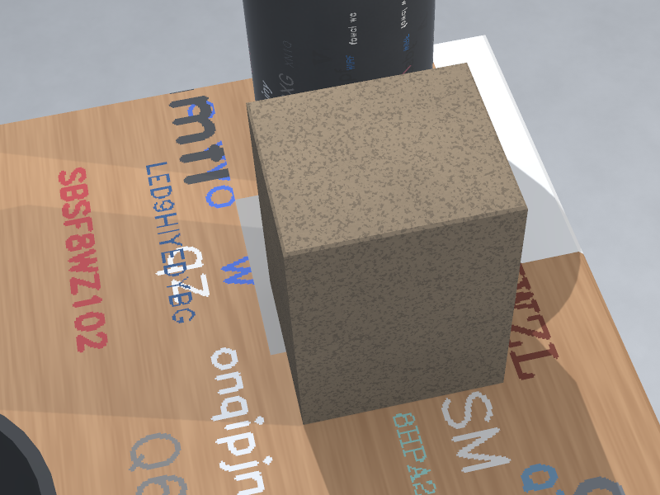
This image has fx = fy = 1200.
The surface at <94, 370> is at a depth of 400 mm.
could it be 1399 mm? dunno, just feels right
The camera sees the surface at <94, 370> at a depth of 400 mm.
